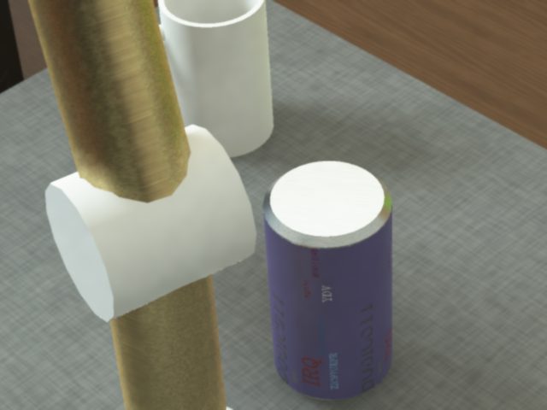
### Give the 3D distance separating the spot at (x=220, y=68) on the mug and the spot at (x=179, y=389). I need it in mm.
304 mm

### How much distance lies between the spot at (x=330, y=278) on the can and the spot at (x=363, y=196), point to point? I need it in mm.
46 mm

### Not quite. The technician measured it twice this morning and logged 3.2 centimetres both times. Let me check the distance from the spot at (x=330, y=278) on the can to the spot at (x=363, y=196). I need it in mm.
32 mm

